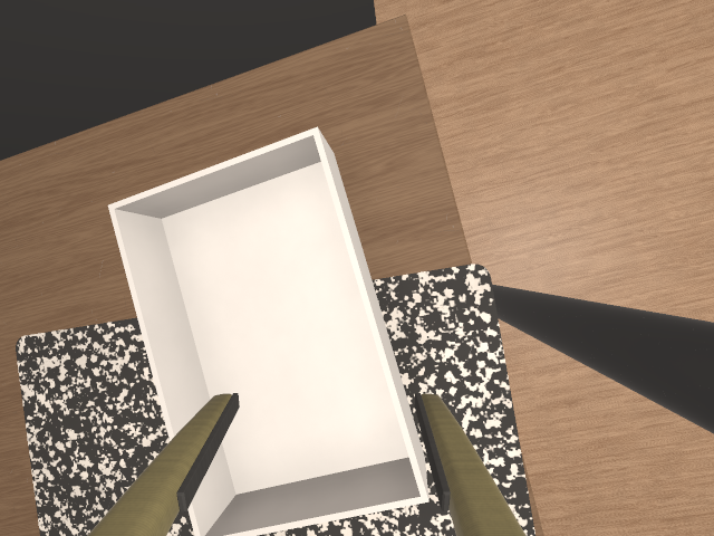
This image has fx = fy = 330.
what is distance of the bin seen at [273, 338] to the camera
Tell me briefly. Looks like 0.291 m.
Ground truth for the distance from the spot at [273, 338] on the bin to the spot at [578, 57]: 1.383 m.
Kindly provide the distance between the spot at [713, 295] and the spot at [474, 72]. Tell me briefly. Straight line: 1.054 m.
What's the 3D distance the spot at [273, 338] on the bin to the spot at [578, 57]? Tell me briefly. 1.383 m, going by the figure you gave.
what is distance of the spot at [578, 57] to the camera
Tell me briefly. 1.112 m.
